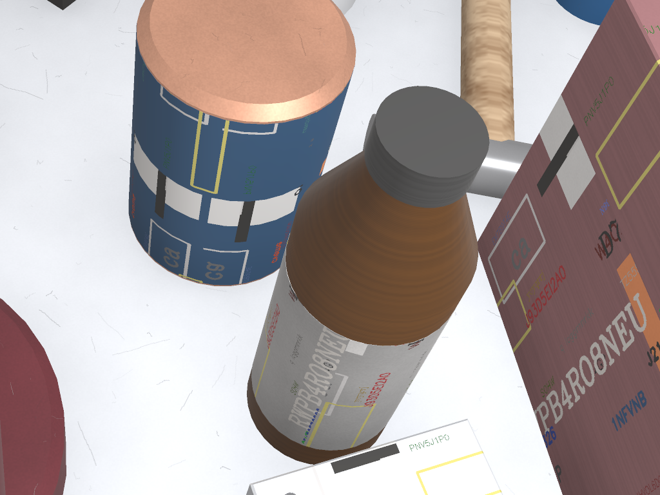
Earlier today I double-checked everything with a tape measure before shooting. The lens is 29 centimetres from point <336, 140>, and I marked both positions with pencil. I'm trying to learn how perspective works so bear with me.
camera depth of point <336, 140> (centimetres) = 29
